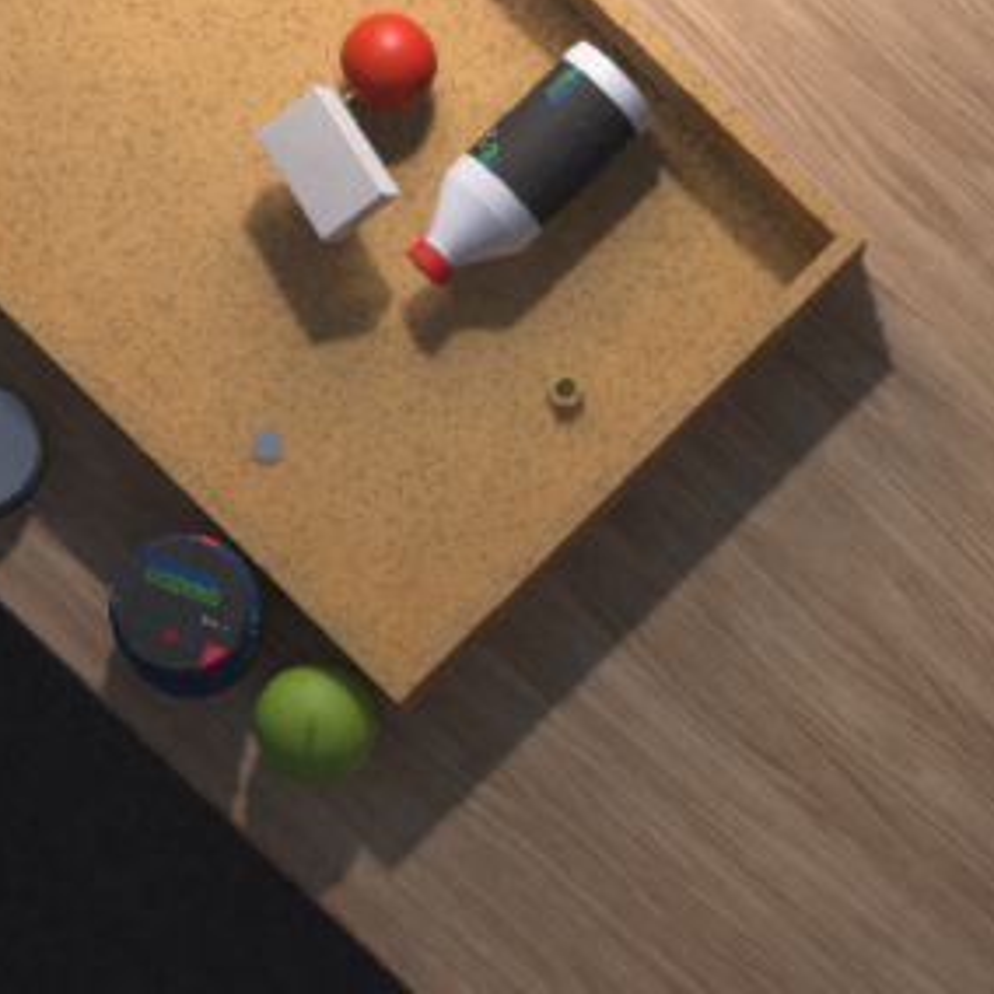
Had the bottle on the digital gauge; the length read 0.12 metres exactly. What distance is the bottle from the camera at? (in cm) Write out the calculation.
Physical size = 12.0 cm (as stated)
Edge pixels: (423, 273), (621, 75)
Apparent size = √((621 − 423)² + (273 − 75)²) = 280 px
Focal length ≈ 6180 px
Depth = focal length × physical size / apparent size = 6180 × 12.0 / 280 = 264.9 cm
